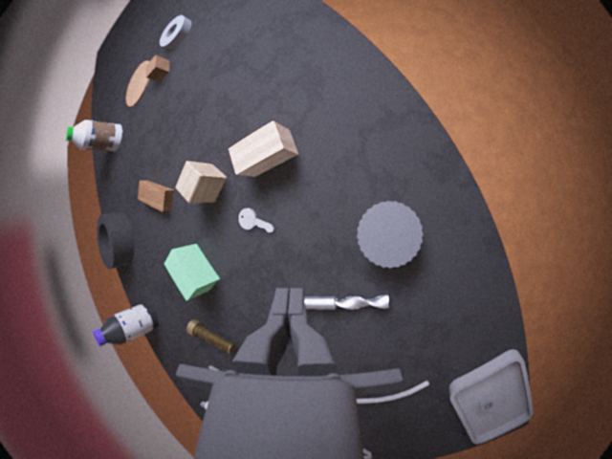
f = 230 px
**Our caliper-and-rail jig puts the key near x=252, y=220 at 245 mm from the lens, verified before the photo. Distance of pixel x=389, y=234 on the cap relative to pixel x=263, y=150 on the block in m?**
0.131

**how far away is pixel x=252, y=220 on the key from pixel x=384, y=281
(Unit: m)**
0.149

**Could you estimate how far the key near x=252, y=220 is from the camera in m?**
0.245

